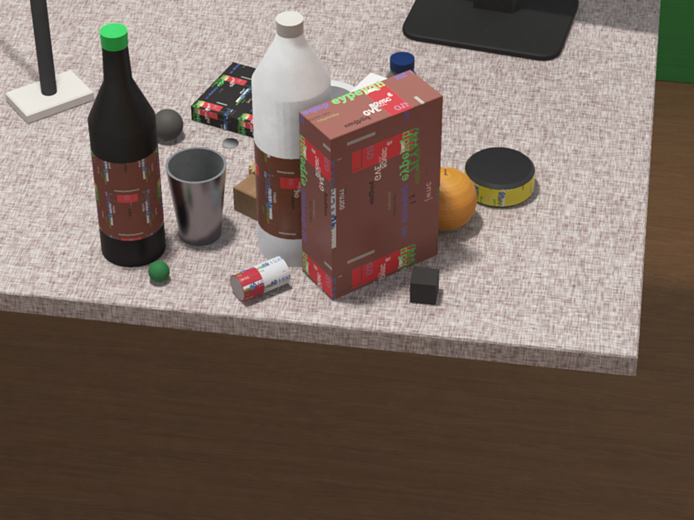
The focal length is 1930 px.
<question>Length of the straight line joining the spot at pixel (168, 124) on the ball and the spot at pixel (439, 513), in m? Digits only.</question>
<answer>0.9</answer>
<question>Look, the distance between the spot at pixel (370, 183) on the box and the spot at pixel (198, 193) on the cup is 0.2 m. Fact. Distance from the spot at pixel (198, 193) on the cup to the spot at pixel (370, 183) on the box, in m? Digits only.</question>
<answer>0.2</answer>
